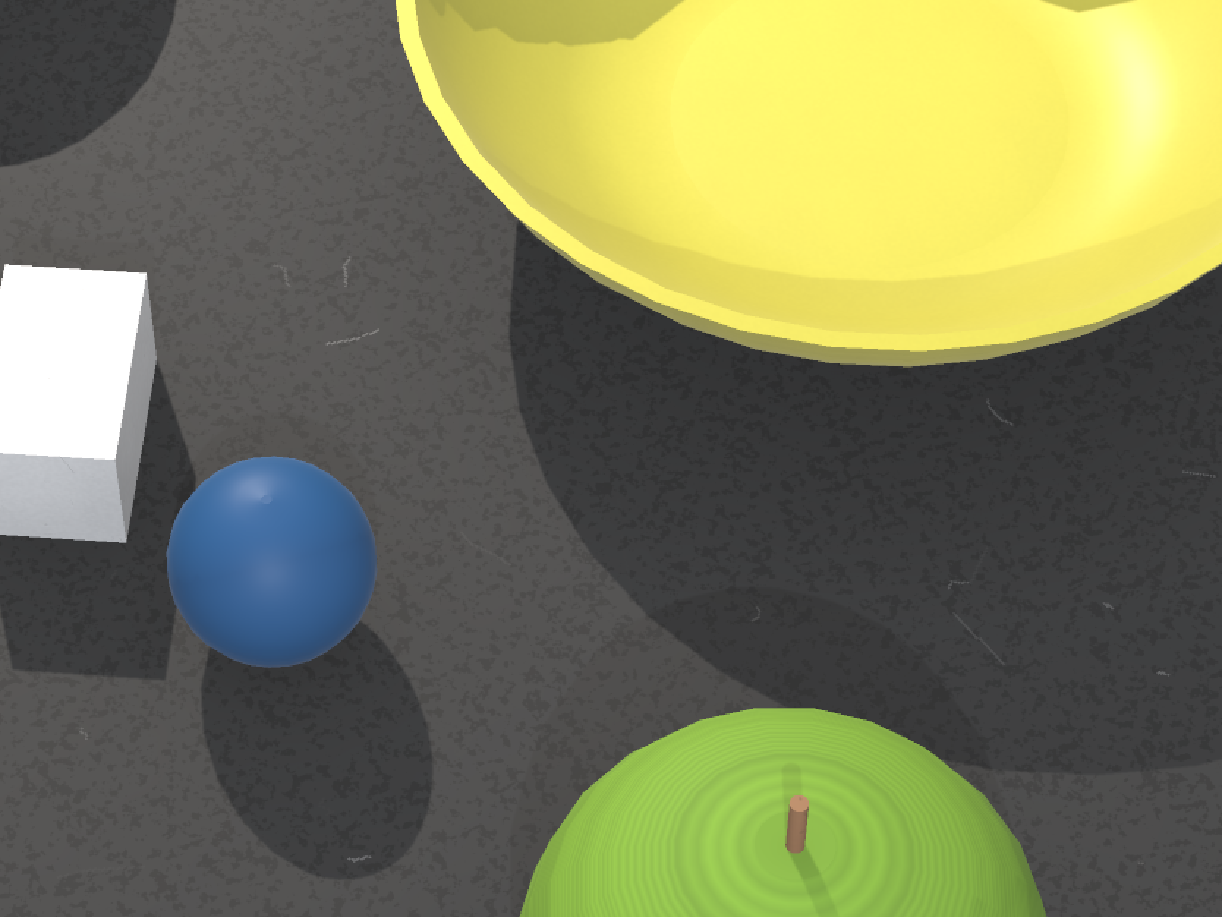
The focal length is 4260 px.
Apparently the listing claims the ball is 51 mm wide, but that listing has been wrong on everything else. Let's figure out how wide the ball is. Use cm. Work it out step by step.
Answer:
Depth ≈ 63.5 cm
Endpoints: (167, 562), (375, 562)
Apparent size = 375 - 167 = 208 px
Real size = depth × apparent size / focal length = 63.5 × 208 / 4260 = 3.1 cm
